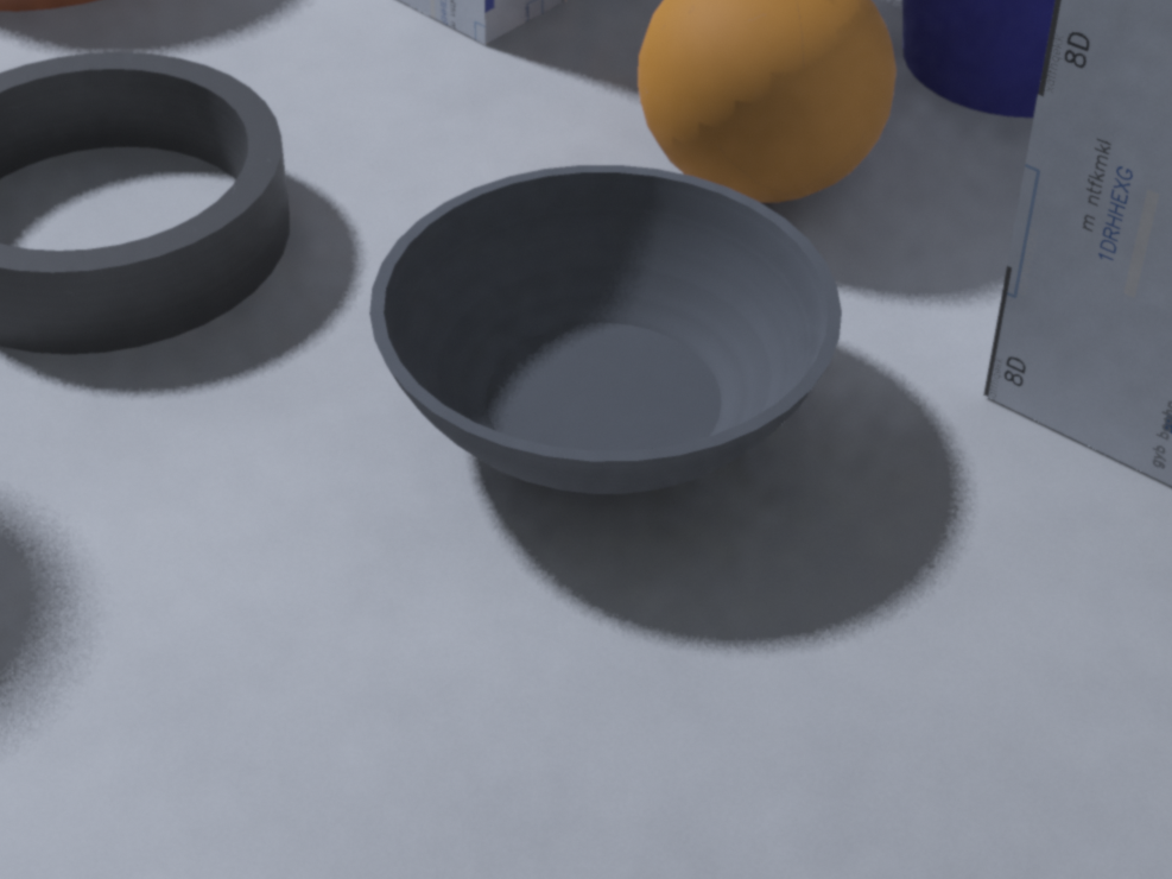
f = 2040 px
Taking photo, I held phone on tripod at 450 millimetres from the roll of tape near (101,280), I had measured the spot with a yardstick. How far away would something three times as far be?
1350 millimetres
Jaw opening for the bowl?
97 millimetres
